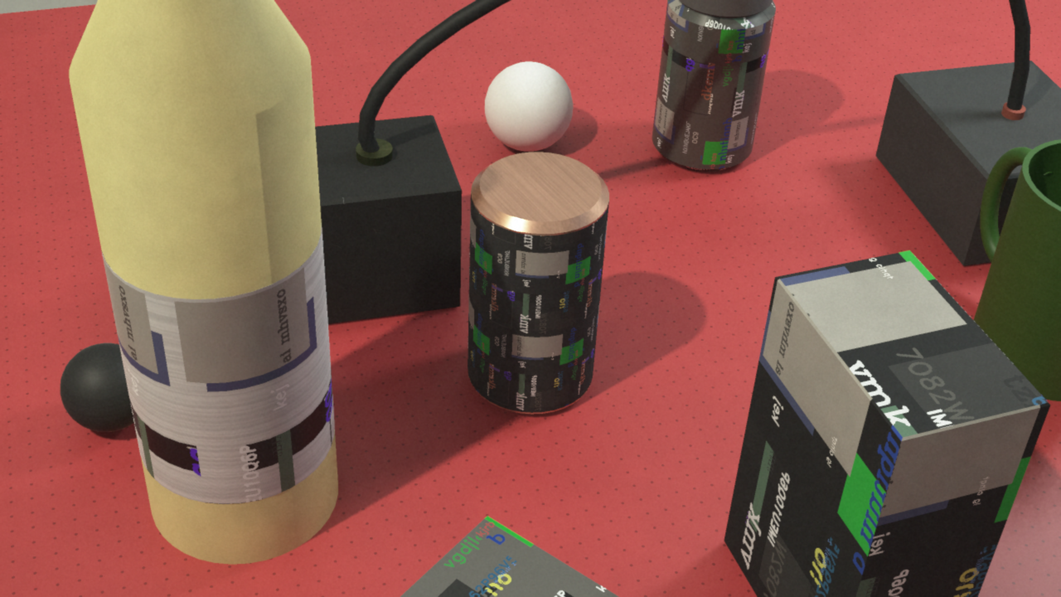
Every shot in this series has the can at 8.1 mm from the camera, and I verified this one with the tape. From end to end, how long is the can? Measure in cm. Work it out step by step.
8.1 mm can't be right, so I'll go by the picture.
Distance from the camera ~ 69.6 cm
Opposite edges: (531, 414), (541, 153)
Apparent size = sqrt((541 - 531)**2 + (414 - 153)**2) = 261 px
Focal length ~ 1400 px
Physical size = distance from the camera * apparent size / focal length = 69.6 * 261 / 1400 = 13.0 cm
